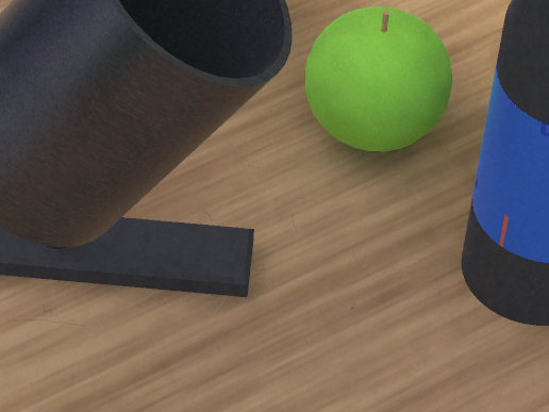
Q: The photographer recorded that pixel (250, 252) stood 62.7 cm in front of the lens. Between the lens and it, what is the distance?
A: 62.7 cm.
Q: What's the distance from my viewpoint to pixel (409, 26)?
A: 64.6 cm.
